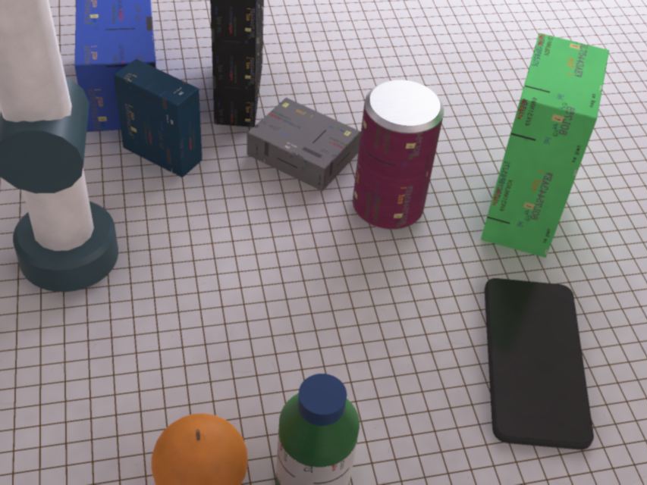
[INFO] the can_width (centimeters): 6.4
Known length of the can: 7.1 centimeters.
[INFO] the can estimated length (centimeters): 7.1
